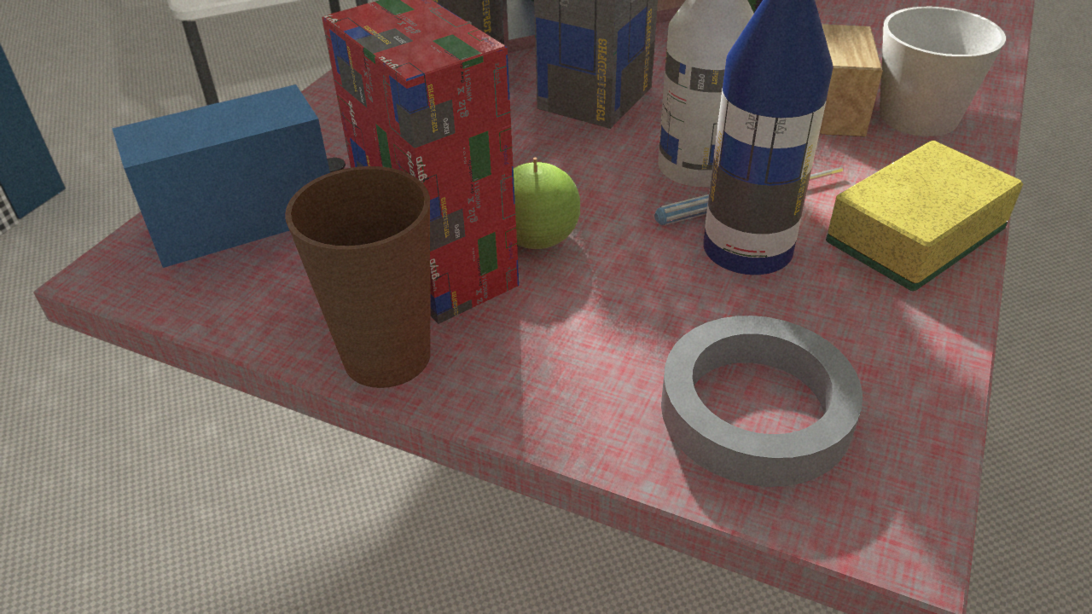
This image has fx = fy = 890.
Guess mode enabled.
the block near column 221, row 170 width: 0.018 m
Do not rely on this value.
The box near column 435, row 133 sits 0.481 m from the camera.
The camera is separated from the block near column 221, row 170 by 0.59 m.
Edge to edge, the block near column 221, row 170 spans 0.125 m.
